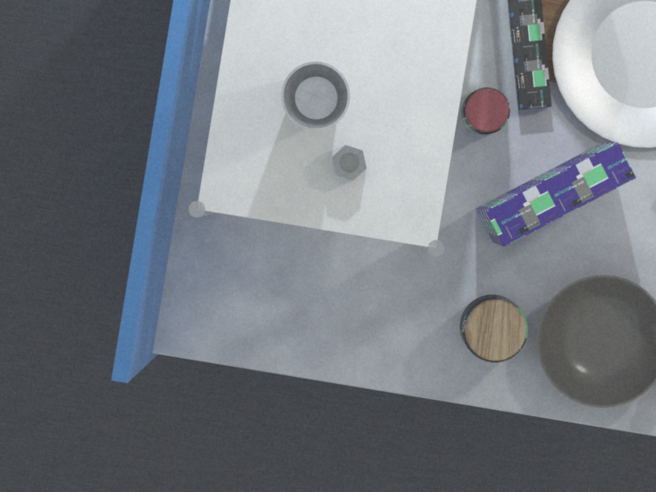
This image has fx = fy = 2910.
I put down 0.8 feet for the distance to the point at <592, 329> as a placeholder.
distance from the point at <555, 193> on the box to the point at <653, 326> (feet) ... 1.2
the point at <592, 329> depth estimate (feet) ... 13.2
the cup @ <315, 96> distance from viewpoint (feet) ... 11.6
